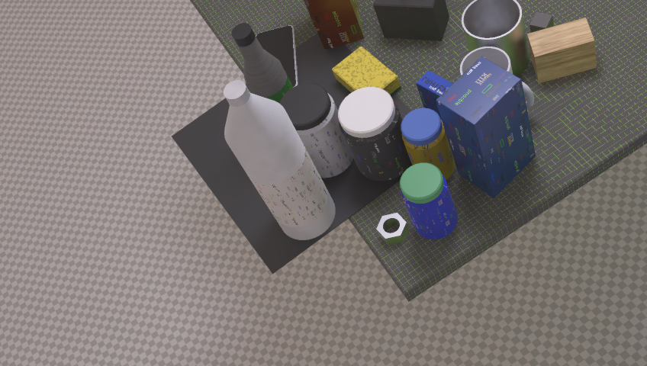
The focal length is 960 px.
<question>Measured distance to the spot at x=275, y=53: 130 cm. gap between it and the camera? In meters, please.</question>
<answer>1.3m</answer>
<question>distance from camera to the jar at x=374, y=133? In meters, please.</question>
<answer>1.07m</answer>
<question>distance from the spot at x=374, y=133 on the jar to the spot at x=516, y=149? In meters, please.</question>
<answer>0.16m</answer>
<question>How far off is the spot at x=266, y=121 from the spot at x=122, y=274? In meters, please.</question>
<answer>1m</answer>
